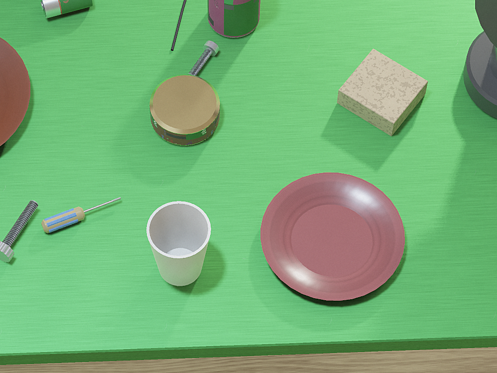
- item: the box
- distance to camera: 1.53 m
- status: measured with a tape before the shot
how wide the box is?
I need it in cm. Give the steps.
Depth = 153.0 cm, as given
Endpoints: (352, 73), (412, 110)
Span in pixels = √((412 − 352)² + (110 − 73)²) = 70 px
Focal length ≈ 1610 px
Real span = depth × span in pixels / focal length = 153.0 × 70 / 1610 = 6.7 cm
